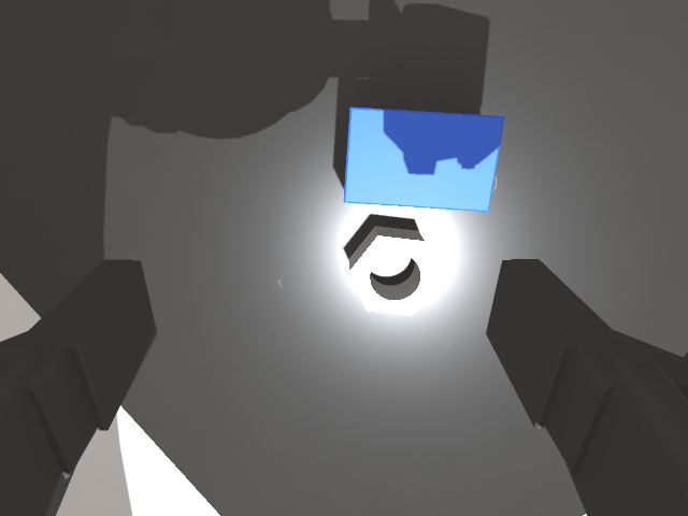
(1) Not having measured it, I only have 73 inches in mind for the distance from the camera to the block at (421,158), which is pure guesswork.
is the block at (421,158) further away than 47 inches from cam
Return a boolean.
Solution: False
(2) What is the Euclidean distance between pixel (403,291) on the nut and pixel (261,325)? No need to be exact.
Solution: 3 inches or so.
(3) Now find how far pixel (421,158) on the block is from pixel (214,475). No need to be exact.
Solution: Estimated: 9 inches.
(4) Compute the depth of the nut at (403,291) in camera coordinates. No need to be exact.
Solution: Around 9 inches.
